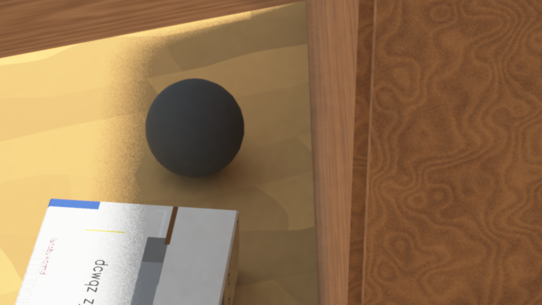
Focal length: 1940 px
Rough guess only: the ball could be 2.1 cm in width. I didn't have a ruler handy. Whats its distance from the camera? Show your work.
Real size ~ 3.9 cm
Edges: (147, 115), (242, 141)
Apparent size = sqrt((242 - 147)**2 + (141 - 115)**2) = 98 px
Depth = focal length * real size / apparent size = 1940 * 3.9 / 98 = 77.2 cm
